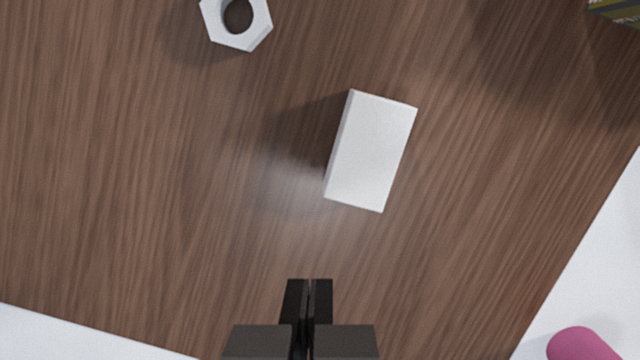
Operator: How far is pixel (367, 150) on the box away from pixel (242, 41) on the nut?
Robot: Roughly 0.089 meters
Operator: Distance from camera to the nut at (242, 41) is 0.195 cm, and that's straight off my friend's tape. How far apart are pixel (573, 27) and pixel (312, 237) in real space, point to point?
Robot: Roughly 0.198 meters
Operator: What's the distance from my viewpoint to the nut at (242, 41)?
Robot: 0.195 cm can't be right. It looks like about 0.195 meters.
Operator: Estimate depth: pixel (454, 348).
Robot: Roughly 0.27 meters
